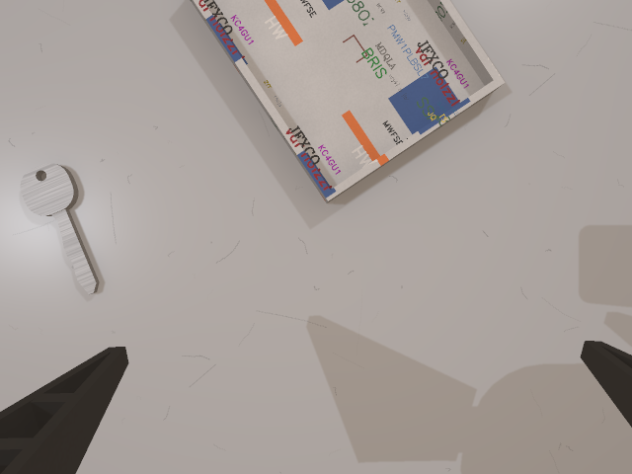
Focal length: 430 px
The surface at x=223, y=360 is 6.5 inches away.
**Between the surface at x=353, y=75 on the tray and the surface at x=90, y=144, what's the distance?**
I get 4.1 inches.

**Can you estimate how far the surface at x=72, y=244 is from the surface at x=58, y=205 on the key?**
Straight line: 0.6 inches.

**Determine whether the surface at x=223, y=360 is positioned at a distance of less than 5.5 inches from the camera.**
no

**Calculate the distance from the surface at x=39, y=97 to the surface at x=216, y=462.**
6.1 inches

